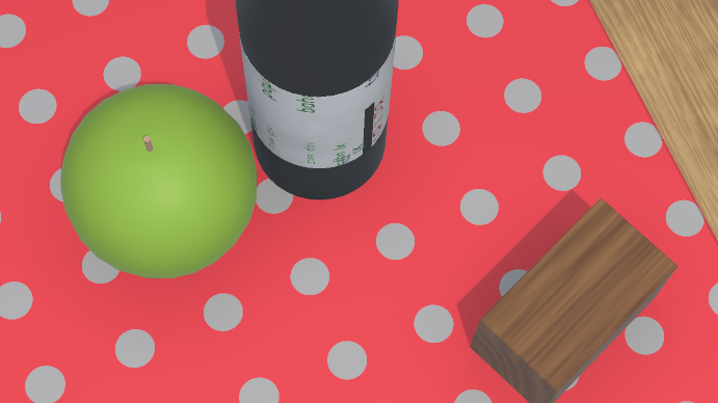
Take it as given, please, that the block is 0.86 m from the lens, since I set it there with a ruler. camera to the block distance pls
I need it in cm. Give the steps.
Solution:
Depth: about 86.0 cm (as stated)
Answer: 86.0 cm
